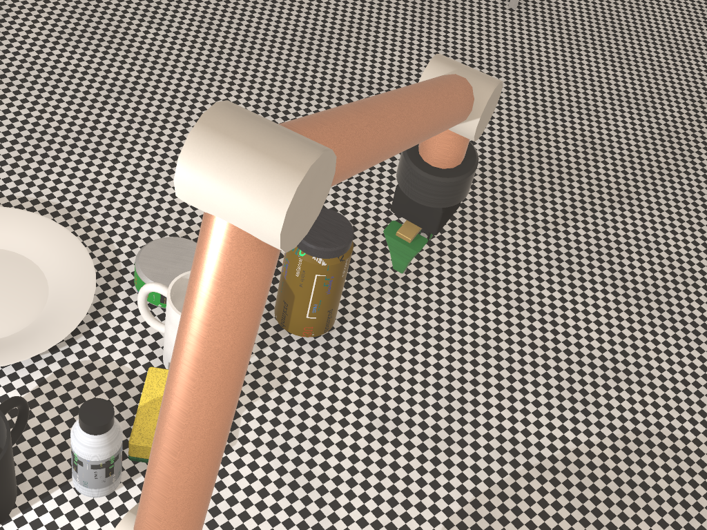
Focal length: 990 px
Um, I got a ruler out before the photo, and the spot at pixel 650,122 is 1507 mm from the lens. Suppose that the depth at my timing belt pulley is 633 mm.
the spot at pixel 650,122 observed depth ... 1507 mm.
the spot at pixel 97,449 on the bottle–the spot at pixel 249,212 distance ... 439 mm.
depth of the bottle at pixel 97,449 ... 856 mm.
